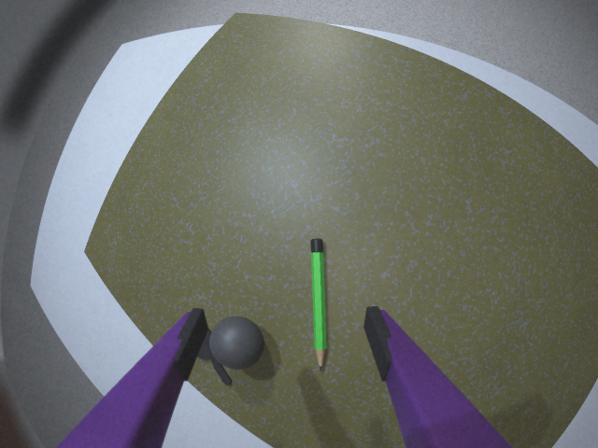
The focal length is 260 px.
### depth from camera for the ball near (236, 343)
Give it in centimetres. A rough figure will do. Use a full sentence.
In camera coordinates, the ball near (236, 343) has a depth of 15 cm.

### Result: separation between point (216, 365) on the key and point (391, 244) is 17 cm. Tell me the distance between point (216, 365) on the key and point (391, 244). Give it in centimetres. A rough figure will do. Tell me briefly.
Straight-line distance, point (216, 365) on the key to point (391, 244): 17 cm.

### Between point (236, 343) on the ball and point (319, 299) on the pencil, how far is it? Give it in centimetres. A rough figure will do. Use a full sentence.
As the crow flies, point (319, 299) on the pencil to point (236, 343) on the ball is 6 cm.

